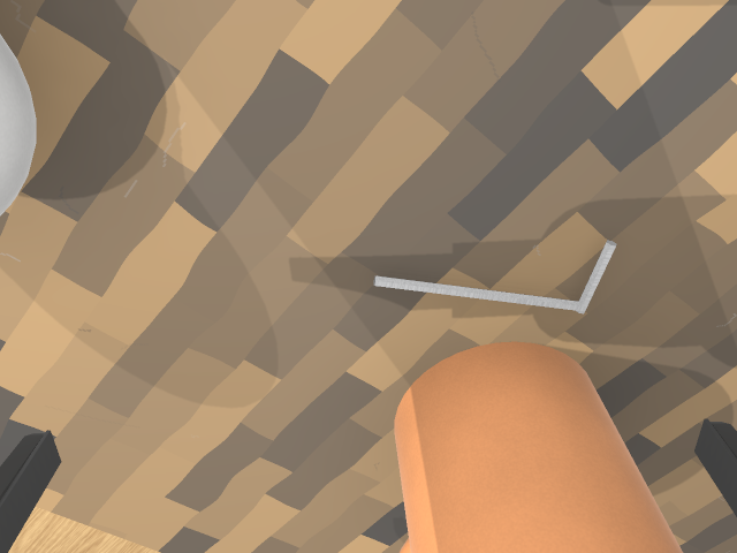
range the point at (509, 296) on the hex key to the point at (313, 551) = 13.8 cm.
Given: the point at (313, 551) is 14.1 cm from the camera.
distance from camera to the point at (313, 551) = 14.1 cm.
